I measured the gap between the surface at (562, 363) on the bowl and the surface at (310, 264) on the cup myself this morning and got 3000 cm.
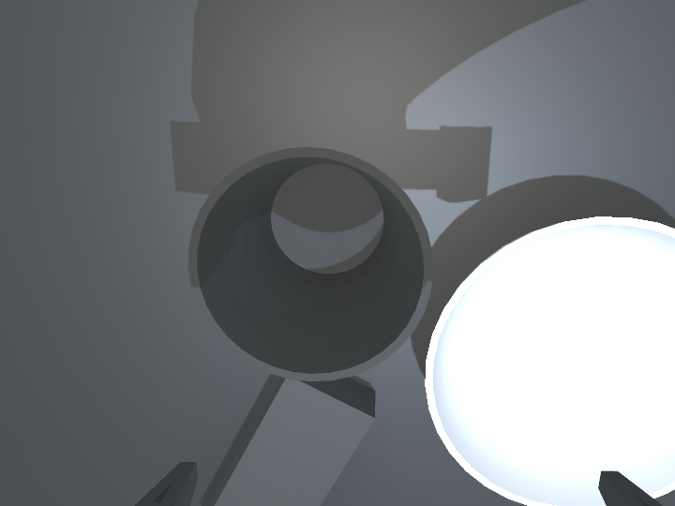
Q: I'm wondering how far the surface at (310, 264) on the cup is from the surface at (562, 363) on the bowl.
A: About 12.5 cm, going by the photo. Is 3000 cm a typo?
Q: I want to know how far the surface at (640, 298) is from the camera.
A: 25.7 cm.
